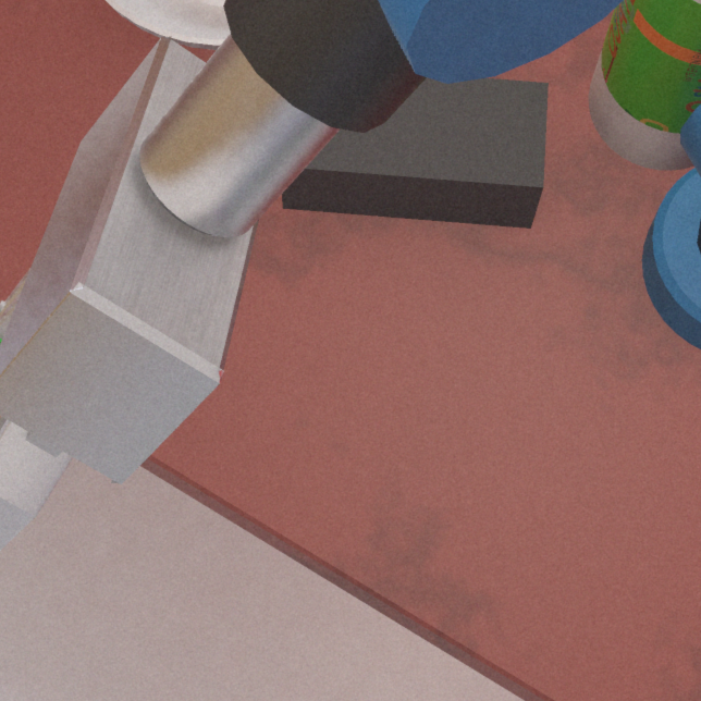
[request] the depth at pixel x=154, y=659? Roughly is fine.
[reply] Its depth is about 60 in.
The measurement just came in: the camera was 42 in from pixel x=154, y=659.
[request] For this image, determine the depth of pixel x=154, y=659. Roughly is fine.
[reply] It's 42 in, as stated.
